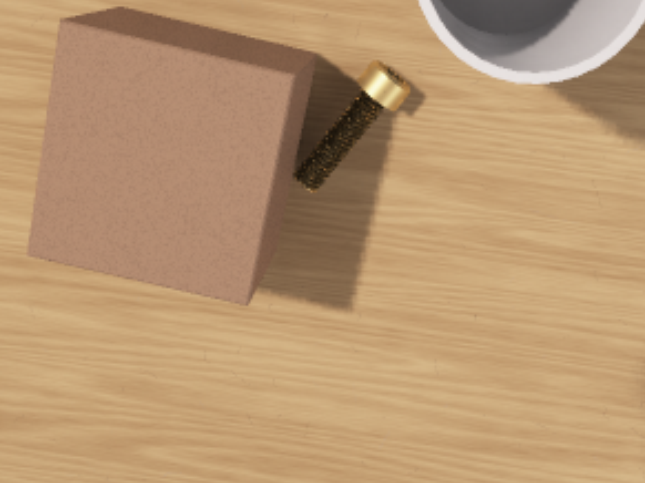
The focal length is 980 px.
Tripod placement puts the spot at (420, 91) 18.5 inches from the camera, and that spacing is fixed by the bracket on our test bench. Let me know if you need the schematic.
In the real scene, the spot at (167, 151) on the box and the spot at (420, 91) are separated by 5.2 inches, point to point.
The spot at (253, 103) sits 15.7 inches from the camera.
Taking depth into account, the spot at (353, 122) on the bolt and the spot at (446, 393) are 6.1 inches apart.
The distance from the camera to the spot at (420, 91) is 18.5 inches.
